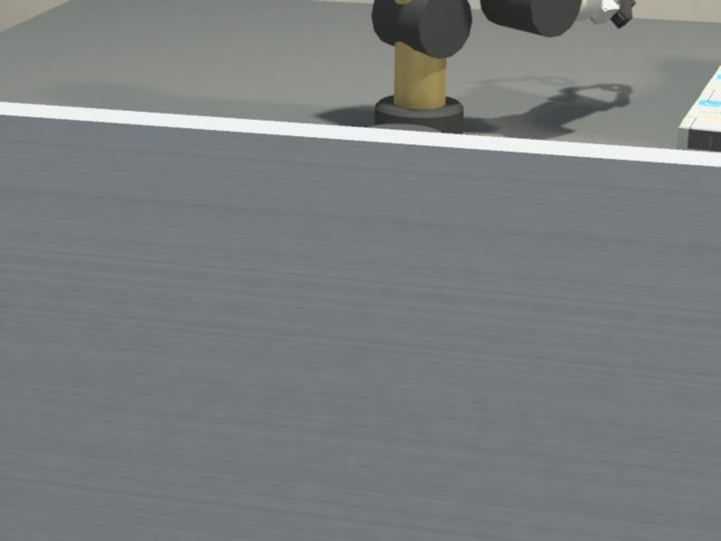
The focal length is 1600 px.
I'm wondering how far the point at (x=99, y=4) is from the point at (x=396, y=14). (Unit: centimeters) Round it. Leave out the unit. 86
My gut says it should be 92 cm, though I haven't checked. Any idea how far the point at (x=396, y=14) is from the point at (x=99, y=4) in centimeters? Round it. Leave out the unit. 86
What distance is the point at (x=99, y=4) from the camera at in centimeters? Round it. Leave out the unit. 239
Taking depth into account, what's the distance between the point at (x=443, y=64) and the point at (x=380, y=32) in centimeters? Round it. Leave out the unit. 7
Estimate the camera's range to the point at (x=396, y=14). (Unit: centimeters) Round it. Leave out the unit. 165
